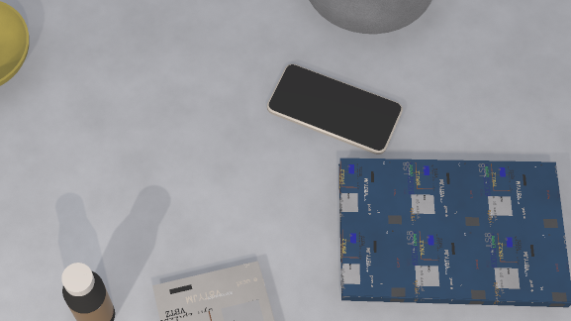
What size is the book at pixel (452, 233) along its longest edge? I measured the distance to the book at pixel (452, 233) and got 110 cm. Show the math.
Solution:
Distance from the camera ~ 110.0 cm, as given
Edges: (340, 230), (564, 234)
Apparent size = sqrt((564 - 340)**2 + (234 - 230)**2) = 224 px
Focal length ~ 920 px
Real size = distance from the camera * apparent size / focal length = 110.0 * 224 / 920 = 26.8 cm
